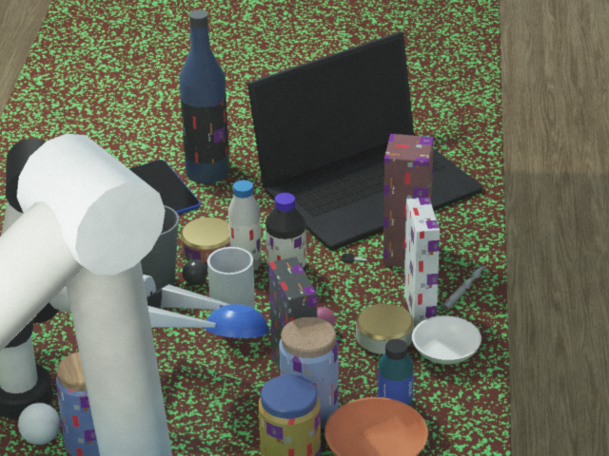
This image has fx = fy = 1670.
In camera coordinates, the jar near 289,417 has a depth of 2.19 m.
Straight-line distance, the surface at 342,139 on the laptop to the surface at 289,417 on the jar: 0.77 m.
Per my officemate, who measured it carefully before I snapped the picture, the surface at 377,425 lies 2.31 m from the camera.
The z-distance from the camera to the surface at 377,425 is 2.31 m.
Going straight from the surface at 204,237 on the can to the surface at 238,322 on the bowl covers 0.35 m.
